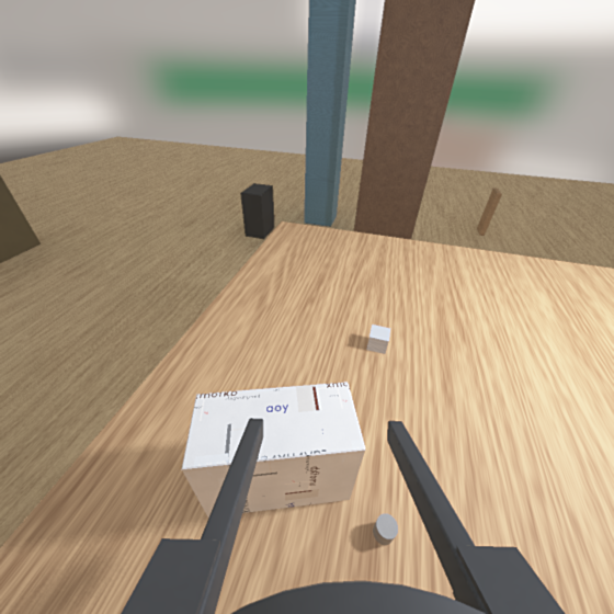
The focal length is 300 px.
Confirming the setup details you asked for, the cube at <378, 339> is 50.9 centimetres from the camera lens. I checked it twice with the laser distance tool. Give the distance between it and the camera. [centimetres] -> 50.9
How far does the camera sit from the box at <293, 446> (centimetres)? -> 26.9
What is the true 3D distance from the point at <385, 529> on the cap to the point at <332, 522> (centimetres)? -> 5.8
